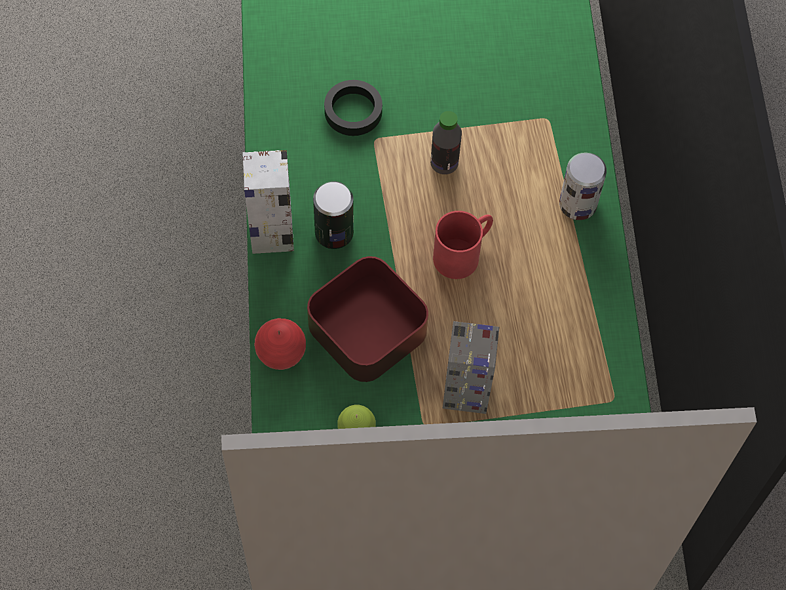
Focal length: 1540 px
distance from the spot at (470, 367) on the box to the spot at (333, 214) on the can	37 centimeters
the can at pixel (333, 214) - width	6 centimeters
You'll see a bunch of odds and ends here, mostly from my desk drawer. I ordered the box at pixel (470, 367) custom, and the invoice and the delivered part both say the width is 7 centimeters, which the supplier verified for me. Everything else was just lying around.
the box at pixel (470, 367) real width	7 centimeters
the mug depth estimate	265 centimeters
